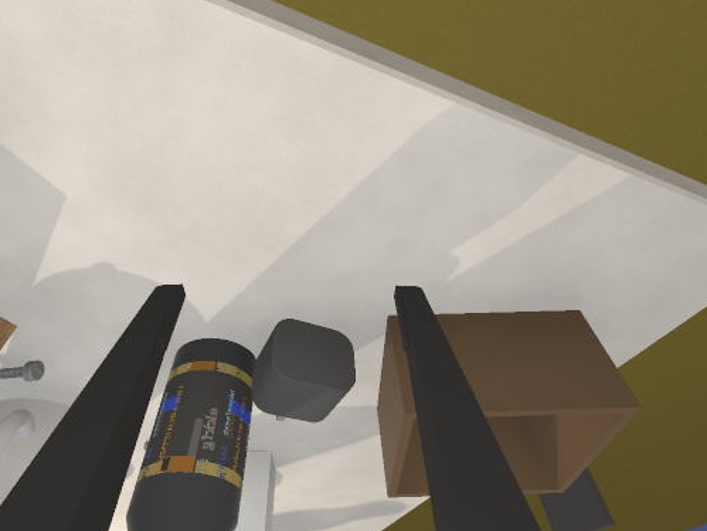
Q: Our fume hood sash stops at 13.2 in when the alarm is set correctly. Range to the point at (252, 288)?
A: In camera coordinates, the point at (252, 288) has a depth of 8.1 in.
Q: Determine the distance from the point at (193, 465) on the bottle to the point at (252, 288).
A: Straight-line distance, the point at (193, 465) on the bottle to the point at (252, 288): 3.2 in.
